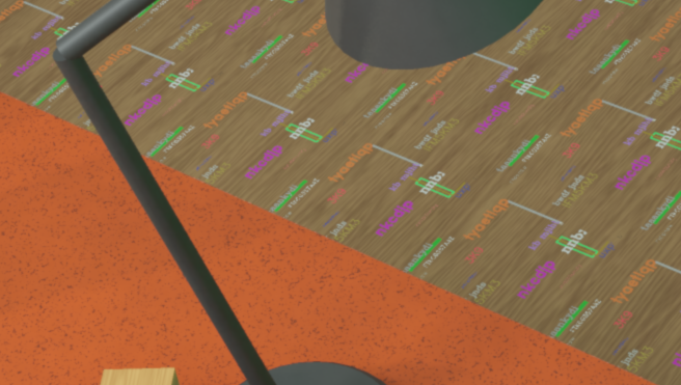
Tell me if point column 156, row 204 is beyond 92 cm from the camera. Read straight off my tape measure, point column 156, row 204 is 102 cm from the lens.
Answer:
yes
